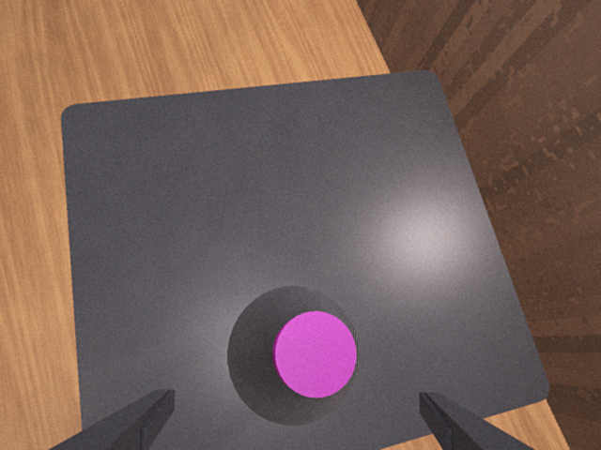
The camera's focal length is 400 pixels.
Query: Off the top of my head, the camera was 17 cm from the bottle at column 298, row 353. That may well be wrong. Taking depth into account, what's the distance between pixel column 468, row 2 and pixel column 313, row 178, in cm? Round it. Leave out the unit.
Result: 53
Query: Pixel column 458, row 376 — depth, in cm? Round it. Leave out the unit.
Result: 35
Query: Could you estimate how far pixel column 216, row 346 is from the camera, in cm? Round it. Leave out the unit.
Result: 33
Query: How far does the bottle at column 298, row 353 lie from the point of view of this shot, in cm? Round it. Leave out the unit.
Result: 14
